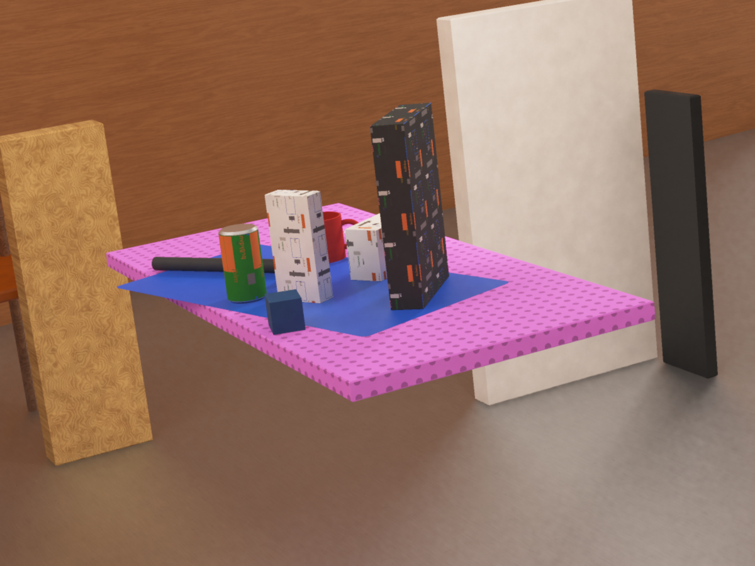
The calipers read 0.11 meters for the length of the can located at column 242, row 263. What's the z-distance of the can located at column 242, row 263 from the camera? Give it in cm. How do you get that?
True span ≈ 11.0 cm (from the question)
Opposite edges: (237, 224), (247, 302)
Span in the image = √((247 − 237)² + (302 − 224)²) = 79 px
Focal length ≈ 1610 px
Distance from the camera = focal length × true span / span in the image = 1610 × 11.0 / 79 = 224.2 cm
